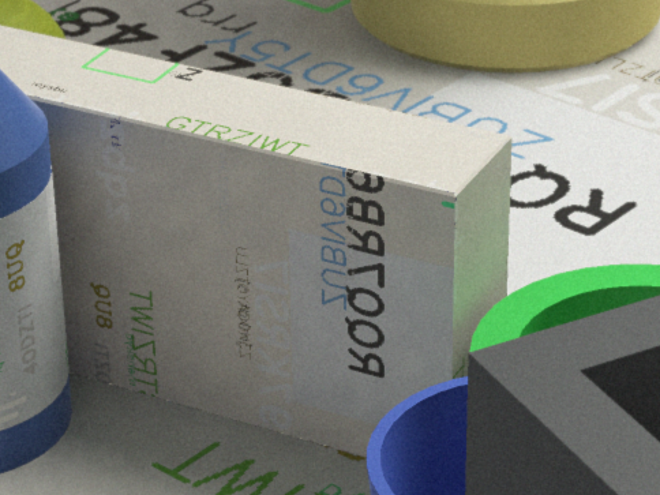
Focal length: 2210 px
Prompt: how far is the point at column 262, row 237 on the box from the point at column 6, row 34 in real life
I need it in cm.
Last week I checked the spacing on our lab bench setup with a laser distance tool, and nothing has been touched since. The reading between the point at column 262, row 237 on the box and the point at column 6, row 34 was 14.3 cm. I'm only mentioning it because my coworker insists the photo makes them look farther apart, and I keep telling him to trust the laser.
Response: 14.3

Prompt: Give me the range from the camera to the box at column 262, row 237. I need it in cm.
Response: 77.7

